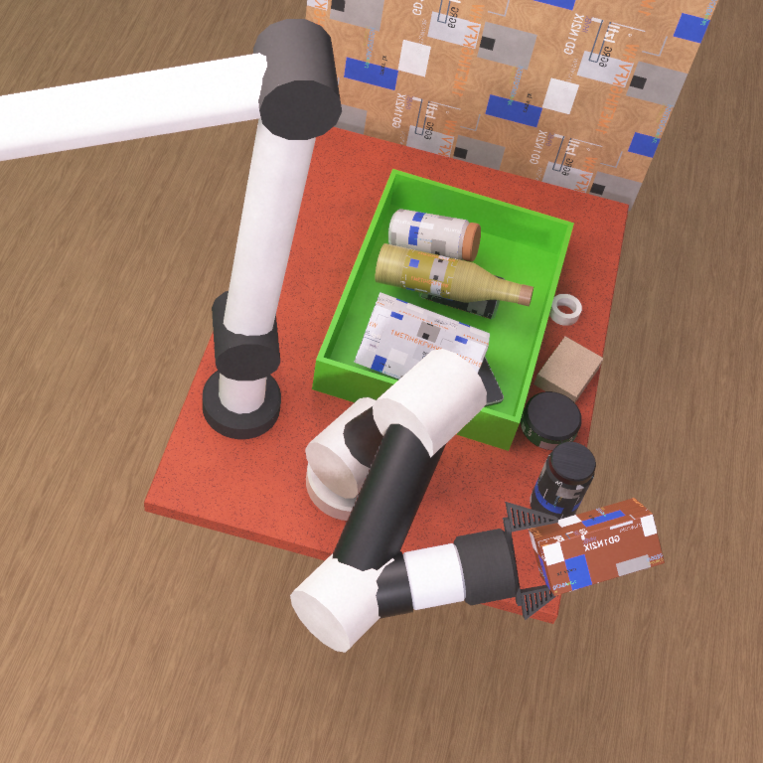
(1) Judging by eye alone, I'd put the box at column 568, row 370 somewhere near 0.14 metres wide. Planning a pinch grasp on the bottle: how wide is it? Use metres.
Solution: 0.06 metres
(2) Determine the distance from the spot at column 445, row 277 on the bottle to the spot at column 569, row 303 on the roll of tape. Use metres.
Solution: 0.25 metres
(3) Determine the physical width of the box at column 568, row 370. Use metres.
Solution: 0.07 metres
